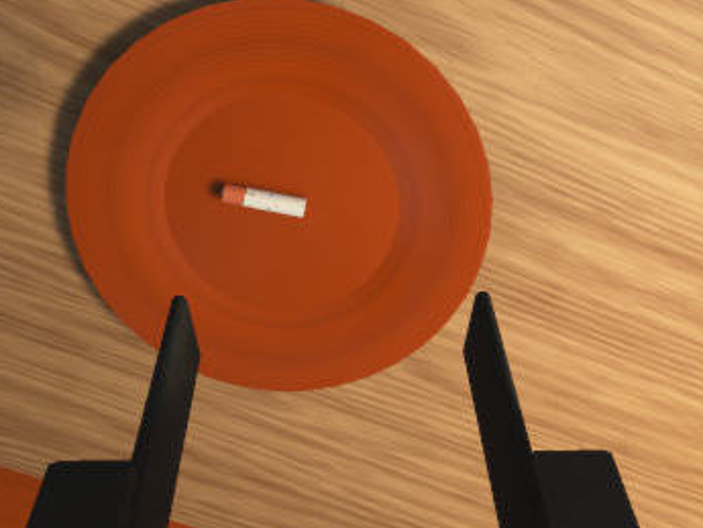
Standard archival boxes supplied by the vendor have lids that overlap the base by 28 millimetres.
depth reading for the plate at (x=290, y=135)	306 millimetres
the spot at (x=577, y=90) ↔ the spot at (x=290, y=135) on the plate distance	150 millimetres
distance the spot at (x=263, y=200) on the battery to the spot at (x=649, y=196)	210 millimetres
